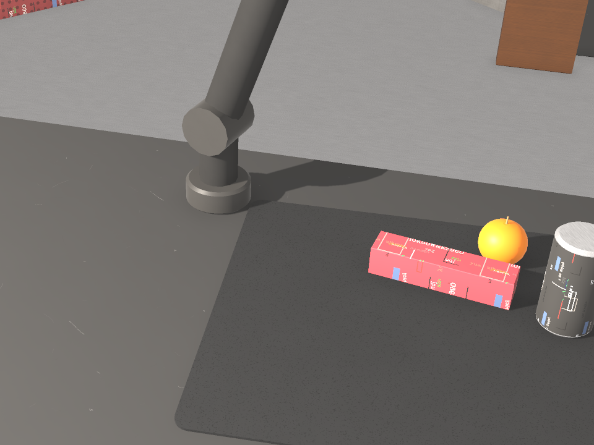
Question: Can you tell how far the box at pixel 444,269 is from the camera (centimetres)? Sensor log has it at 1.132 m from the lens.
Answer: 113.2 cm

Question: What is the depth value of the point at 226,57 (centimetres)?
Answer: Approximately 115.9 cm

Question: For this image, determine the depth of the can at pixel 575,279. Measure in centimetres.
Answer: Approximately 104.2 cm

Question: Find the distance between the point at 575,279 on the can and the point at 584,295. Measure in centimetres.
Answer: Approximately 2.5 cm

